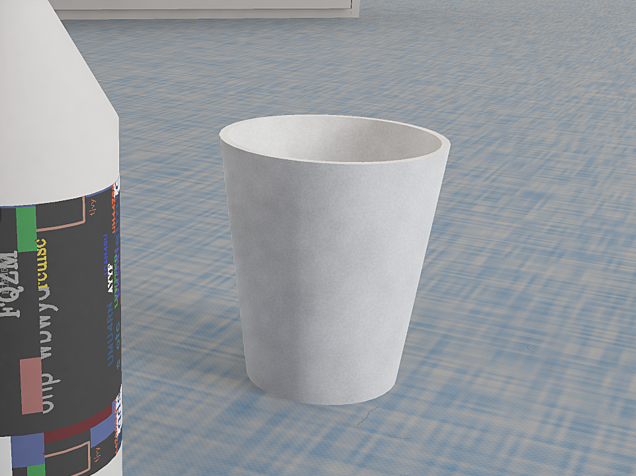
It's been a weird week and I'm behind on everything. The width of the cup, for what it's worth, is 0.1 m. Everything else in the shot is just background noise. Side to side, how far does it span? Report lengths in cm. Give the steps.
Actual size = 10.0 cm (given)
There's nothing to calculate: the width is 10.0 cm.
